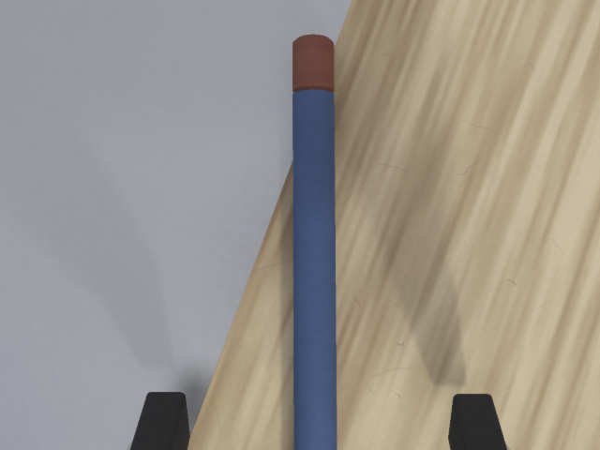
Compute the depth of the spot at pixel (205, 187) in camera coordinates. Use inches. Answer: 7.2
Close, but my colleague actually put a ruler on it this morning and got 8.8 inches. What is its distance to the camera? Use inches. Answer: 8.8
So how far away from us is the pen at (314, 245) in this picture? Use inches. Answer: 8.2
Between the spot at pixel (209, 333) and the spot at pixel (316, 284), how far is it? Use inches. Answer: 1.5
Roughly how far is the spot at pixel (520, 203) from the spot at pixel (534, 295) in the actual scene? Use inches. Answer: 1.1
